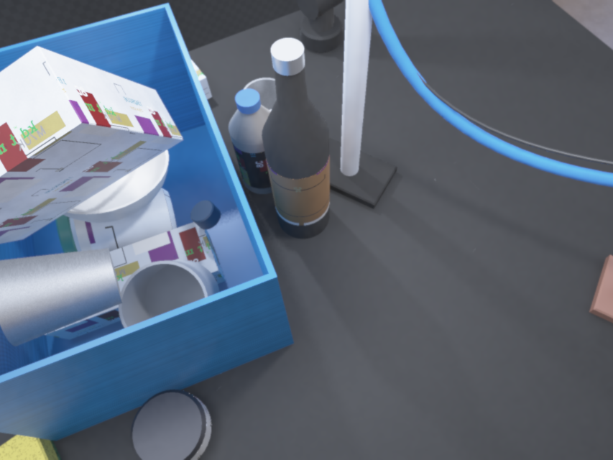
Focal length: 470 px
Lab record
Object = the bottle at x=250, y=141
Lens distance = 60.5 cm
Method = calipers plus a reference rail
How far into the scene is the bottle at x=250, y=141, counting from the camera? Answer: 60.5 cm
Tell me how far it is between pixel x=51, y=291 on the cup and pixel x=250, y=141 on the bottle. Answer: approximately 29.5 cm
